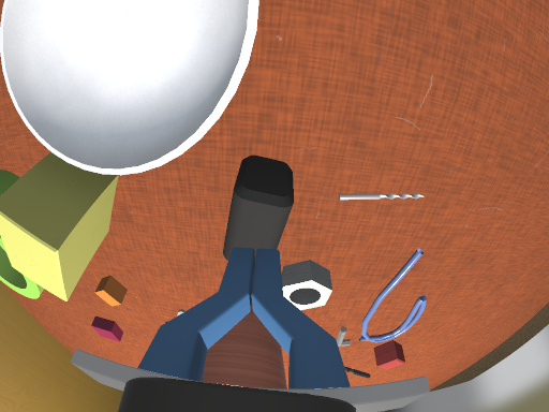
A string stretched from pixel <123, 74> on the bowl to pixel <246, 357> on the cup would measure 7 inches.
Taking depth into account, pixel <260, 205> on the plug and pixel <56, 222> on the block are 4 inches apart.
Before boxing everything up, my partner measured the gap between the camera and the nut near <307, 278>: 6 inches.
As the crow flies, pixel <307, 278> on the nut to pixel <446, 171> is 4 inches.
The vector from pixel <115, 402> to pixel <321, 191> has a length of 43 inches.
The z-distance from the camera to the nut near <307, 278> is 6 inches.
